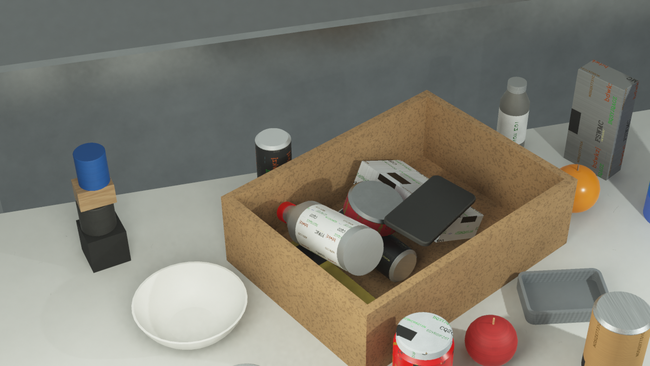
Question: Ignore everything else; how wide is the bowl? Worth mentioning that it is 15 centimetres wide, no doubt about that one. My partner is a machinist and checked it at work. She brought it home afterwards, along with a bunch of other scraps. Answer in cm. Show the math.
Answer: True size ≈ 15.0 cm (as stated)
No estimate is needed, so the answer is 15.0 cm.
